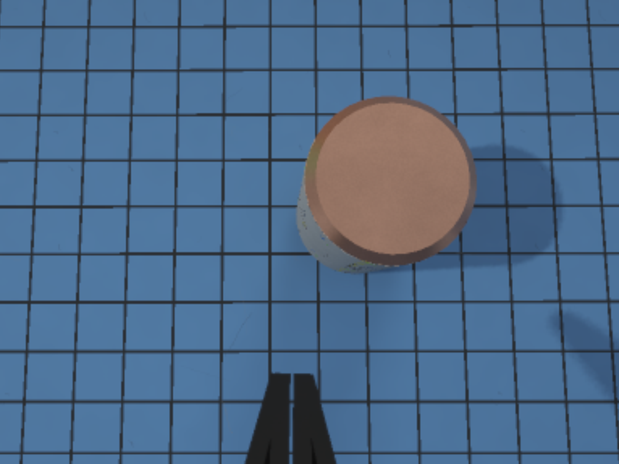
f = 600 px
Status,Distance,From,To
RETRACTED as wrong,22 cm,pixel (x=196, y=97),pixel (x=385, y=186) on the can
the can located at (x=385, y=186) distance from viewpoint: 23 cm.
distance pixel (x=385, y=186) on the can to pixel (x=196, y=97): 17 cm.
